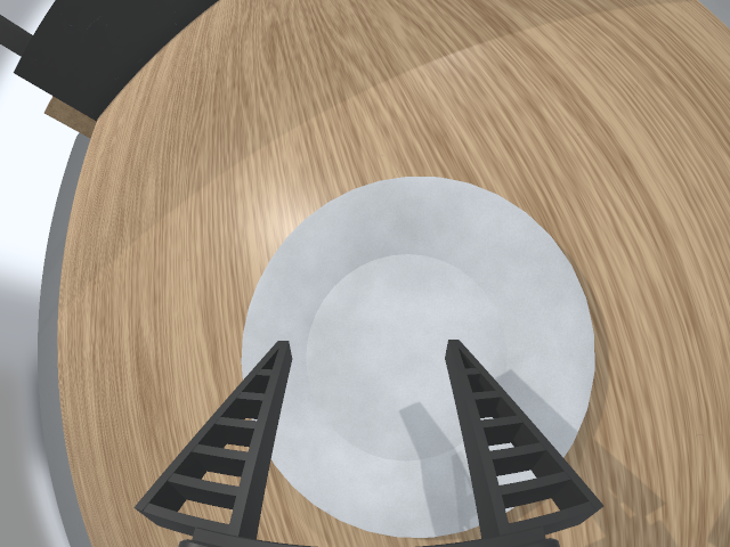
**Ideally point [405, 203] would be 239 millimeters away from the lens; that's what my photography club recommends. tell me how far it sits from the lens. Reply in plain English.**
About 188 millimeters from the camera.

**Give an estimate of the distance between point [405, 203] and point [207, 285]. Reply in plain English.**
Around 177 millimeters.

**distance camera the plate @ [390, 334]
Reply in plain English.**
183 millimeters, roughly.

